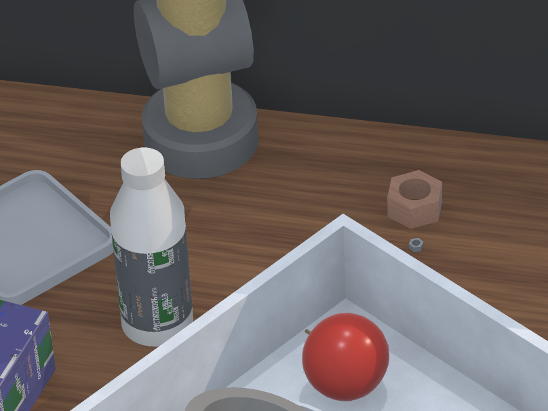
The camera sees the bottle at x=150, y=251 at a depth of 1.91 m.
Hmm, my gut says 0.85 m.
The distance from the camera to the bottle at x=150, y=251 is 1.91 m.
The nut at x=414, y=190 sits 2.07 m from the camera.
